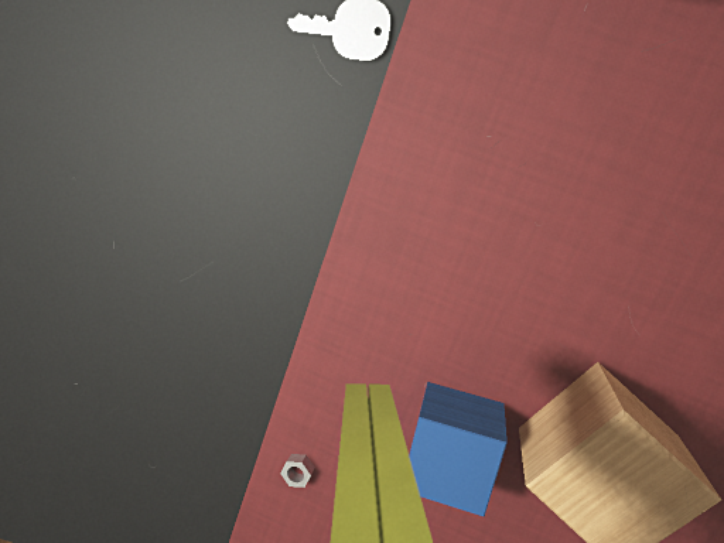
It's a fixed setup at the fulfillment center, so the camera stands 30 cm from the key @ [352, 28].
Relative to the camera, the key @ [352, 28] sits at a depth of 30 cm.
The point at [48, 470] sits 43 cm from the camera.
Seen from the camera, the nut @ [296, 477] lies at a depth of 37 cm.
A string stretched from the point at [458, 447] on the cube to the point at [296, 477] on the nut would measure 13 cm.
